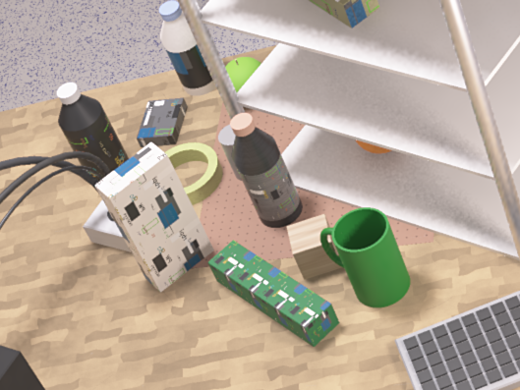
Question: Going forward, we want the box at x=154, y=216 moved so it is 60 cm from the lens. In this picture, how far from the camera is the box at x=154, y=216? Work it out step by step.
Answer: Real size ≈ 9.9 cm
Edge pixels: (123, 235), (188, 199)
Apparent size = sqrt((188 - 123)^2 + (235 - 199)^2) = 74 px
Focal length ≈ 1760 px
Distance from the camera = focal length * real size / apparent size = 1760 * 9.9 / 74 = 235.5 cm
